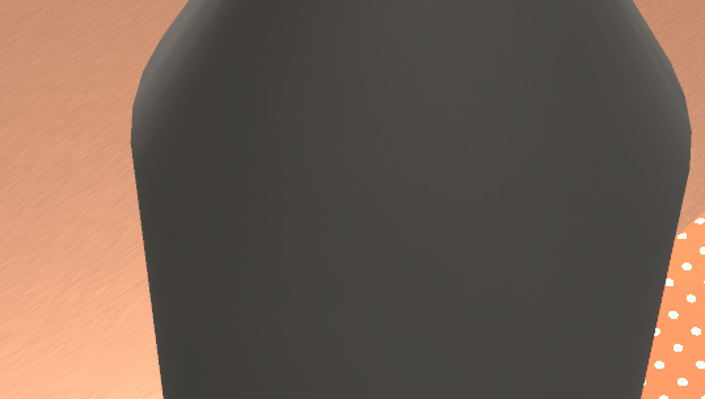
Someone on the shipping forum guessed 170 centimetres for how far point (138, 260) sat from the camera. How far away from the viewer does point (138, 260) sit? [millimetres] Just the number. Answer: 1380
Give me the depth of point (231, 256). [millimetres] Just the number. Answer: 282
